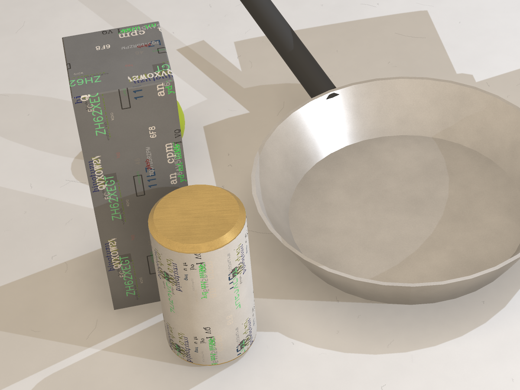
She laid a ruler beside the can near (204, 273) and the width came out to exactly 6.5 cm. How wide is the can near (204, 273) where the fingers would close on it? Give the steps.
Physical size ≈ 6.5 cm (given)
No estimate is needed, so the answer is 6.5 cm.
